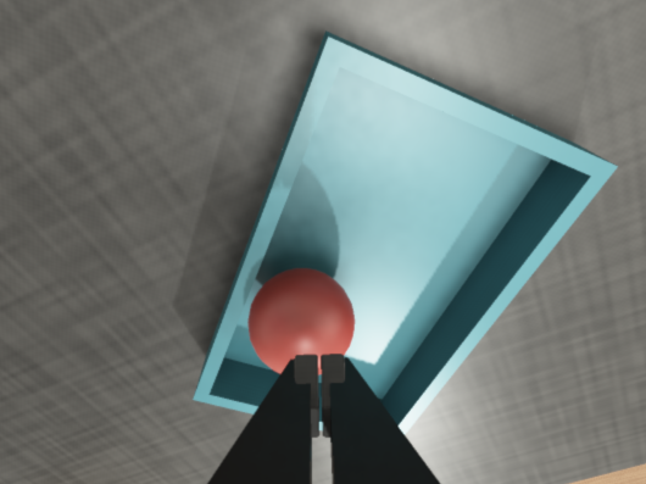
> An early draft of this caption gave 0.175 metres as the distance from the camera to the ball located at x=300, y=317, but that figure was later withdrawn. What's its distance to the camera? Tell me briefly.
Depth: 0.146 metres.
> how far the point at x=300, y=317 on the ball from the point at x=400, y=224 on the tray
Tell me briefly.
My estimate is 0.057 metres.
